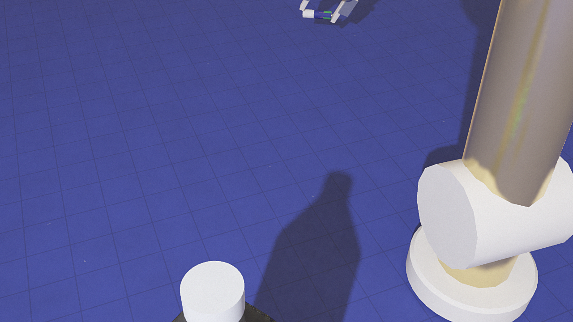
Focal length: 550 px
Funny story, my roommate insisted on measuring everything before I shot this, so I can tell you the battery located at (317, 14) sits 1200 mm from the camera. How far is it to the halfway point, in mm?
600 millimetres
